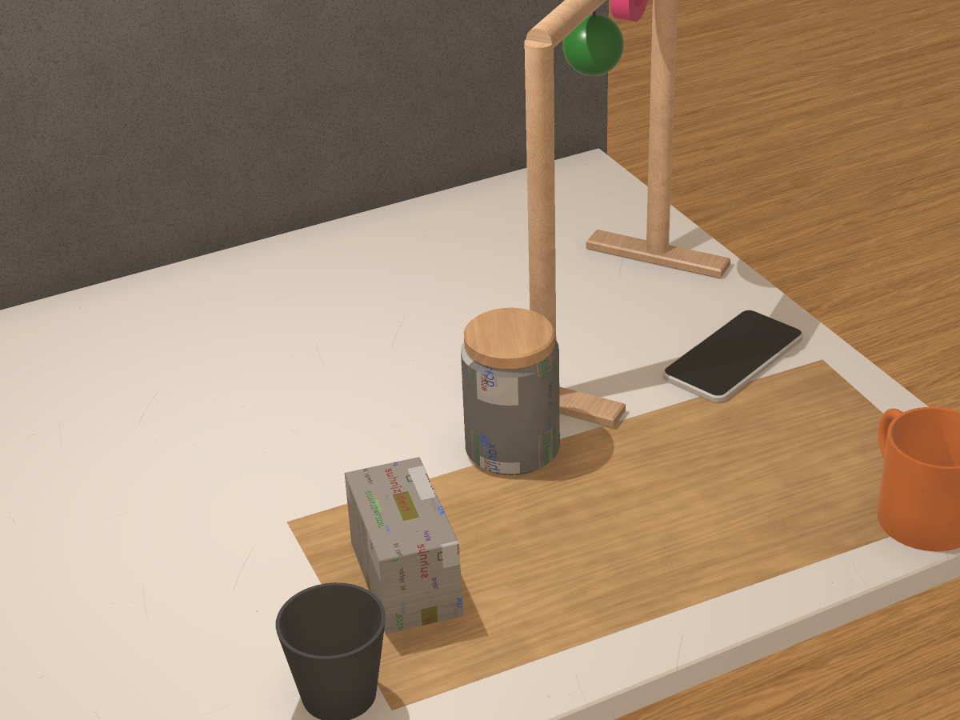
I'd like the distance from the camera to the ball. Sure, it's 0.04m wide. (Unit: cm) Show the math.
Physical size: about 4.0 cm (your figure)
Edge pixels: (573, 67), (618, 26)
Apparent size = sqrt((618 - 573)^2 + (67 - 26)^2) = 61 px
Focal length: about 1660 px
Depth = focal length * physical size / apparent size = 1660 * 4.0 / 61 = 108.9 cm
